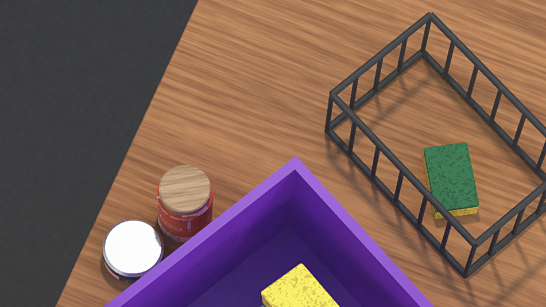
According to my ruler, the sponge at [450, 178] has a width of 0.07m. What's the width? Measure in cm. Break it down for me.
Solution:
Real size ≈ 7.0 cm (as stated)
So the width is 7.0 cm.
